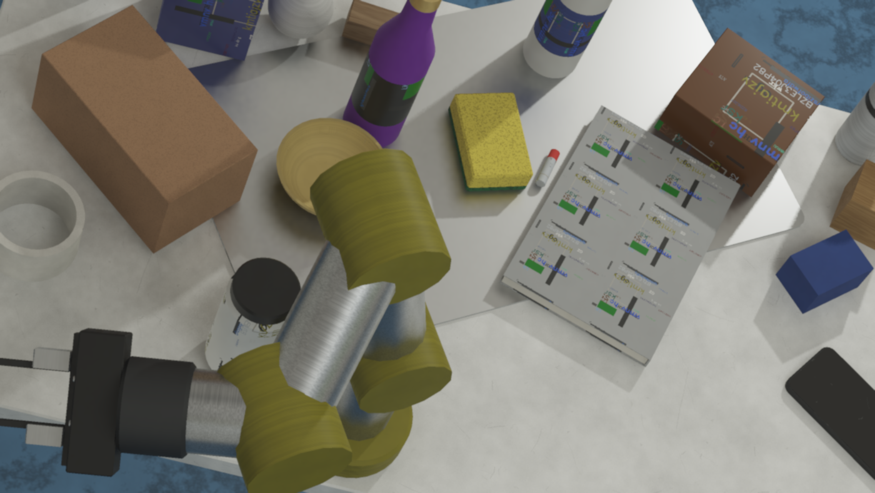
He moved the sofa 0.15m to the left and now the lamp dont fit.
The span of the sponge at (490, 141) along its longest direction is 0.1m.
